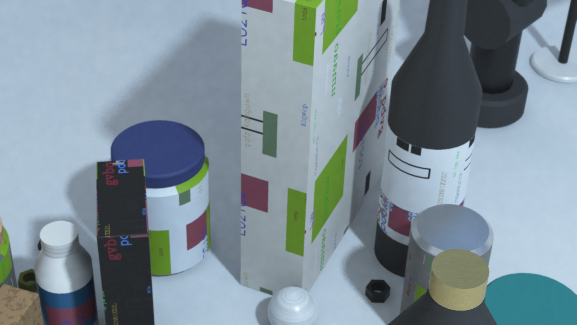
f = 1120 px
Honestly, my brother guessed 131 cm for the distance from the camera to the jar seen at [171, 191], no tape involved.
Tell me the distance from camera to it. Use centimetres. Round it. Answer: 95 cm
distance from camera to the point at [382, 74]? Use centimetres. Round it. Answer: 103 cm
